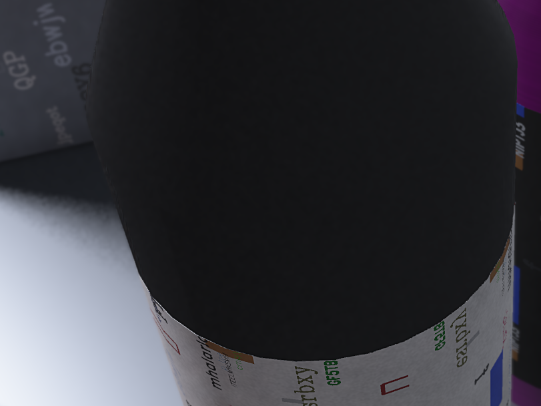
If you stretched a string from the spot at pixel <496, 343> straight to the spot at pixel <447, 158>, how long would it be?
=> 6.5 centimetres
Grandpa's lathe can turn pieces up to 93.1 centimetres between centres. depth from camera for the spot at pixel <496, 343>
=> 24.8 centimetres
